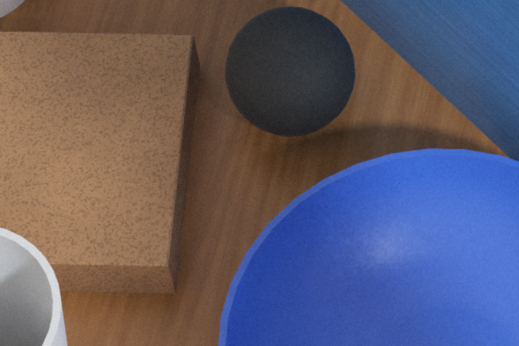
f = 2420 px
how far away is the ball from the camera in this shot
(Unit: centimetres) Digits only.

102.9

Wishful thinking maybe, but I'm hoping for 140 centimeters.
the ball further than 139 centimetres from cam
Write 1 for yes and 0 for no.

0

